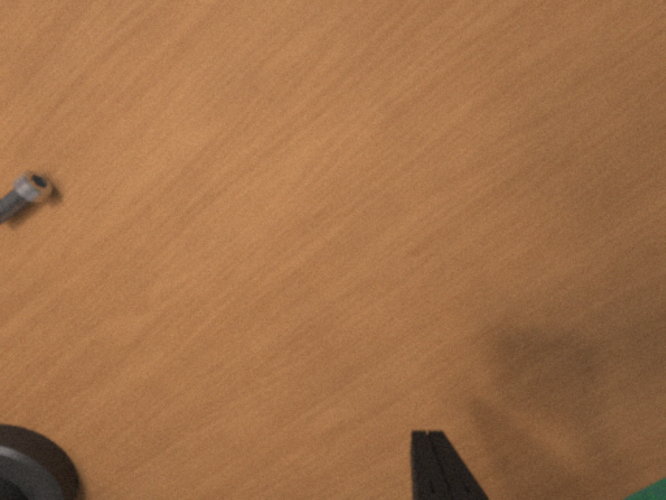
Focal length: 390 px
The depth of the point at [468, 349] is 255 mm.
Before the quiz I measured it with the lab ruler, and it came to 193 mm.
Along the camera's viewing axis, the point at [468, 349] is 193 mm out.
